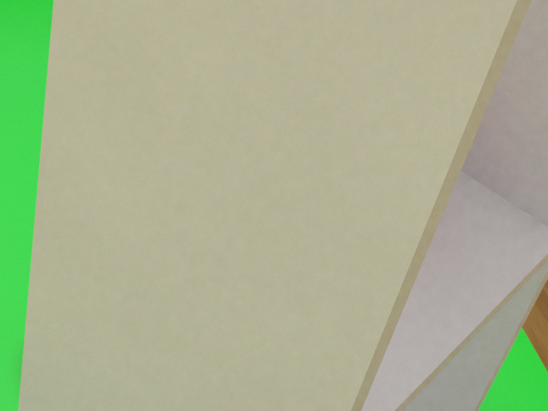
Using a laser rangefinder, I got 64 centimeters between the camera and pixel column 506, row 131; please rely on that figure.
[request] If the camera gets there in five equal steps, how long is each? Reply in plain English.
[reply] It works out to 12.8 centimeters.
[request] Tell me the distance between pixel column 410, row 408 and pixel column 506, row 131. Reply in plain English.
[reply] It comes to 23.8 centimeters.
